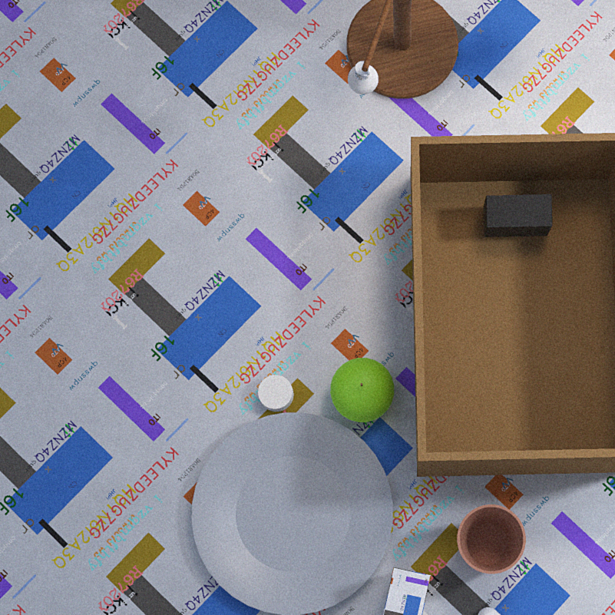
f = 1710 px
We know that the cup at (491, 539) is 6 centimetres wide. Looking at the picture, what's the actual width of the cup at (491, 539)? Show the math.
True size = 6.0 cm, as given
There's nothing to calculate: the width is 6.0 cm.
